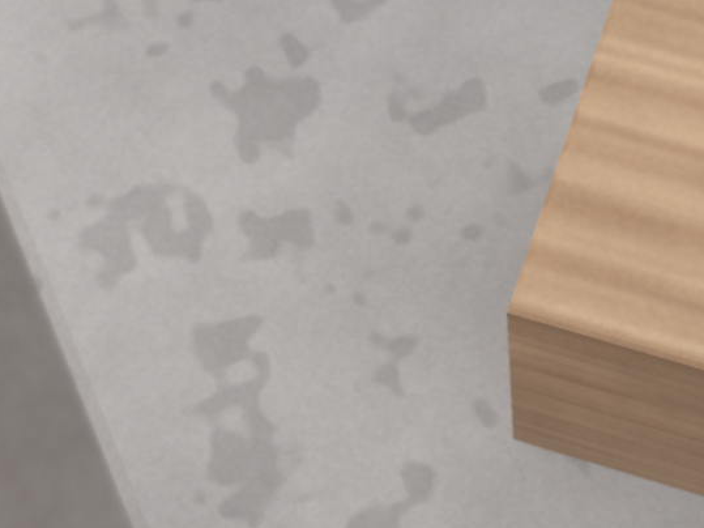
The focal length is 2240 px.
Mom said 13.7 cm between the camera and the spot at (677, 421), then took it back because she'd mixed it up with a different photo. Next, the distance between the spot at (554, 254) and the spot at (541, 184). roughly 5.5 cm
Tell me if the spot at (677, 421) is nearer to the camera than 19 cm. nope
